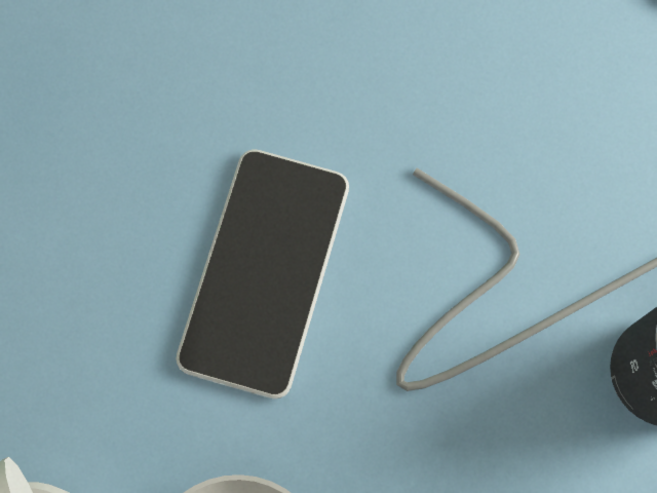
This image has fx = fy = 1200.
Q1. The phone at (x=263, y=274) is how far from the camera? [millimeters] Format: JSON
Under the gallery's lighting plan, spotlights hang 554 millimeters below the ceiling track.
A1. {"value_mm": 795}

